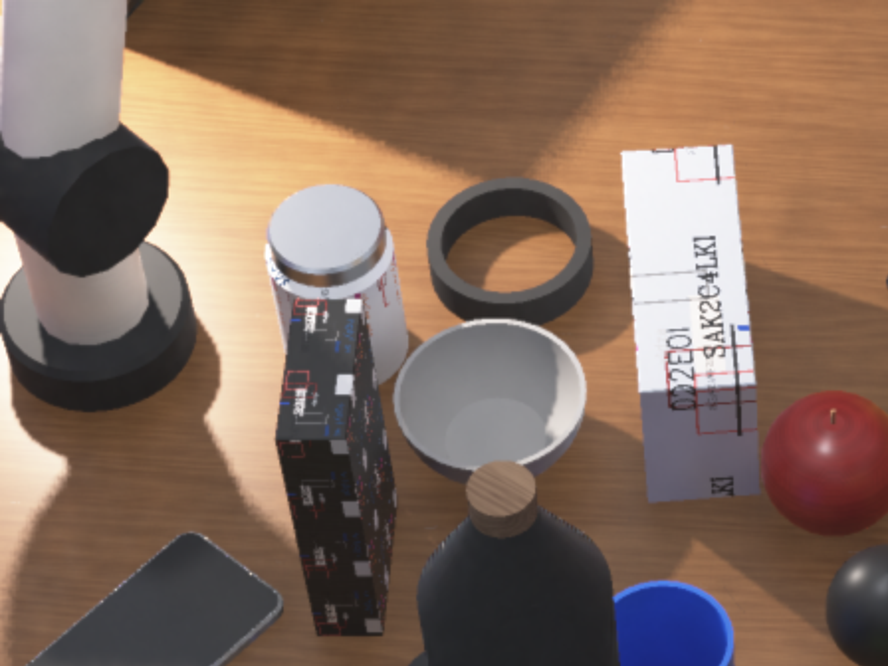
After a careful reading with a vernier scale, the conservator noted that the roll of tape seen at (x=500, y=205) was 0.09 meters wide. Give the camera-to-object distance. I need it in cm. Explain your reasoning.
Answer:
Real span = 9.0 cm (given)
Edge pixels: (429, 252), (591, 252)
Span in the image = 591 - 429 = 162 px
Focal length: about 3580 px
Depth = focal length * real span / span in the image = 3580 * 9.0 / 162 = 198.9 cm
